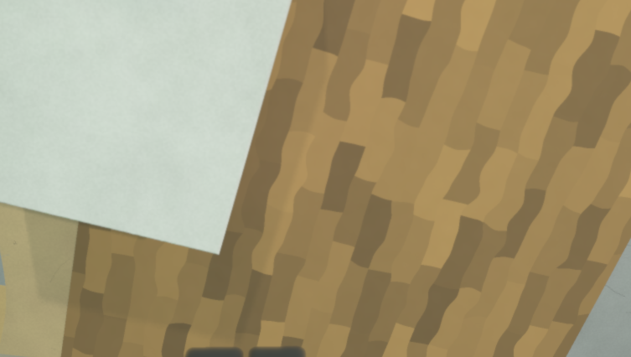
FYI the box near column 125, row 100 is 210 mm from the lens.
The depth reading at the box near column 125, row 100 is 210 mm.
